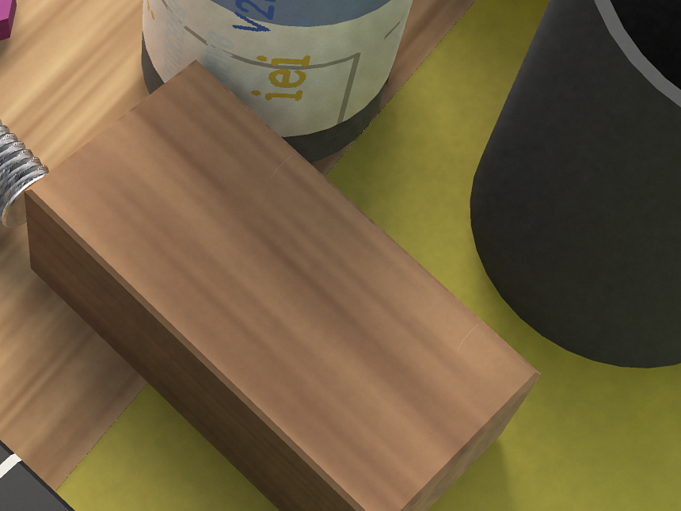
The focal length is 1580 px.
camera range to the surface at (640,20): 36.5 cm
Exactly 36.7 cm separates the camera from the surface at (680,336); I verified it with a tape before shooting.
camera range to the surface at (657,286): 34.3 cm
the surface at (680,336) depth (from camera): 36.7 cm
